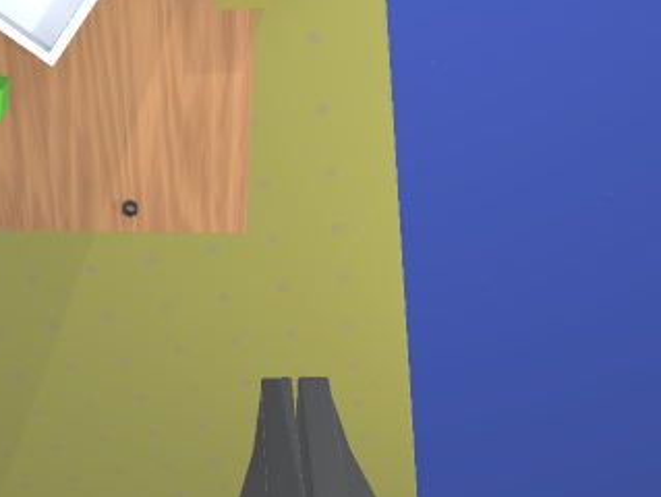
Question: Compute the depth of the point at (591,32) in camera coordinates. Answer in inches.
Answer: 59.2 inches.

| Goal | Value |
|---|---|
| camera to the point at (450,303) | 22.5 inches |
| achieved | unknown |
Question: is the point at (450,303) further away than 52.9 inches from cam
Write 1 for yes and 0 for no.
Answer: 1

